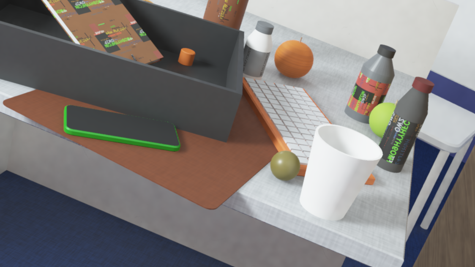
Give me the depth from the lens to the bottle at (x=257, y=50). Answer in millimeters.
roughly 1152 millimetres
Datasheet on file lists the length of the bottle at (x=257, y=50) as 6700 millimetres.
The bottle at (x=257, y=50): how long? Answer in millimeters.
Roughly 100 millimetres. The 6700 millimetres figure must have the wrong number or unit.
